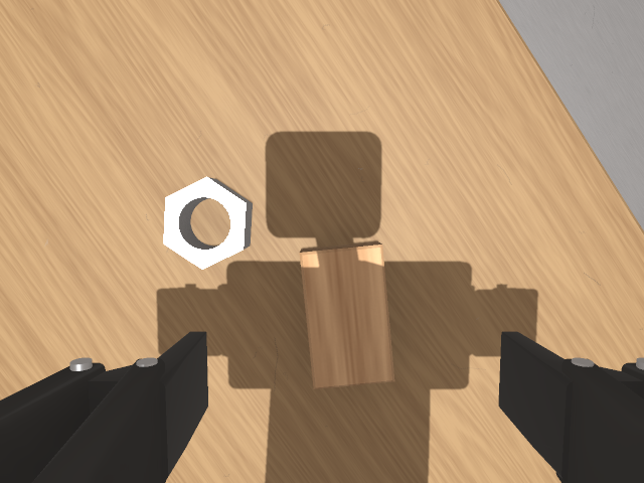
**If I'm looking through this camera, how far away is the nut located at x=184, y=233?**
0.188 meters

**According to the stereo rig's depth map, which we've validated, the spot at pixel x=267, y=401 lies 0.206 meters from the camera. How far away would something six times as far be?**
1.236 meters

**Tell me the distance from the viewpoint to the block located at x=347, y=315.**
0.185 meters

